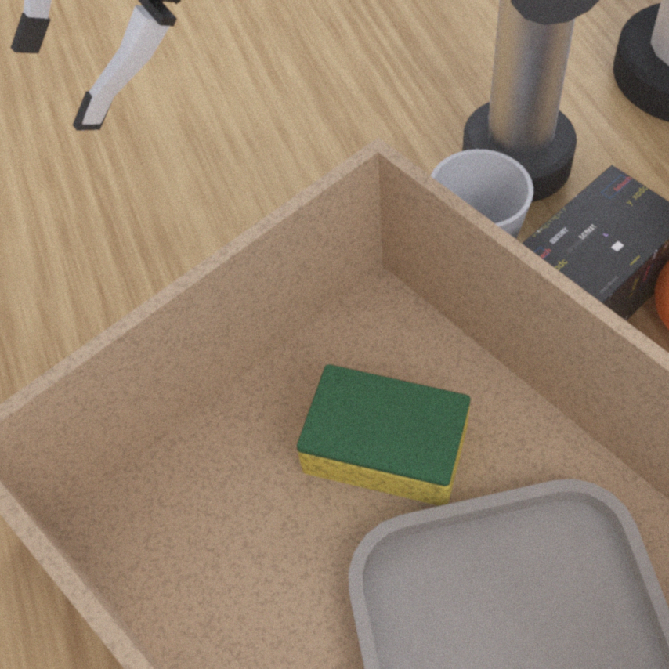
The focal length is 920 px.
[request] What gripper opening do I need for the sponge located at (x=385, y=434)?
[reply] 9.5 centimeters
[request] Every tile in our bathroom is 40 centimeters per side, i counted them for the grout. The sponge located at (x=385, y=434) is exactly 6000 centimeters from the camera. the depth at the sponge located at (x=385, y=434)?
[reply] 6000 centimeters can't be right. It looks like about 55 centimeters.
